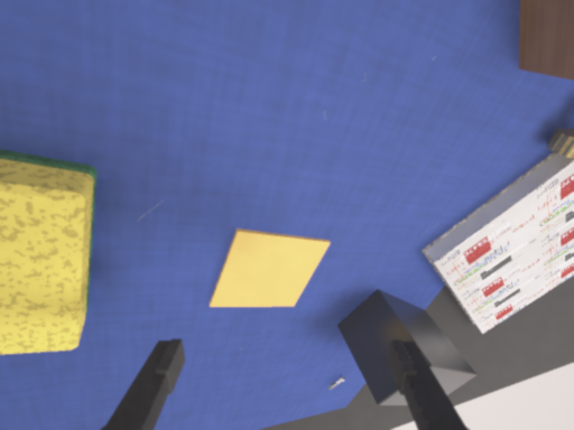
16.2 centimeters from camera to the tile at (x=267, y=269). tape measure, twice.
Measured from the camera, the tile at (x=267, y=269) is 16.2 centimeters away.
